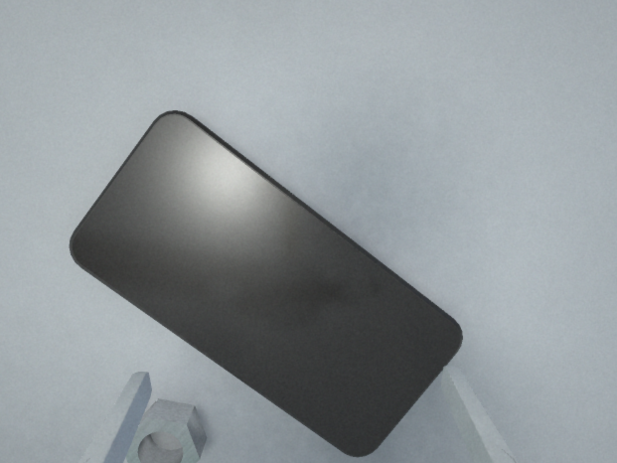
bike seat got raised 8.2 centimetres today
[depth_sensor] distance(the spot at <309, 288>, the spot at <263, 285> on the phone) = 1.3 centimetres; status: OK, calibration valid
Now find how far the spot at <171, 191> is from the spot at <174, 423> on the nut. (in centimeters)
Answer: about 6.5 cm
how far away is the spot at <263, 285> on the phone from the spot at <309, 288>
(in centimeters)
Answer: 1.3 cm
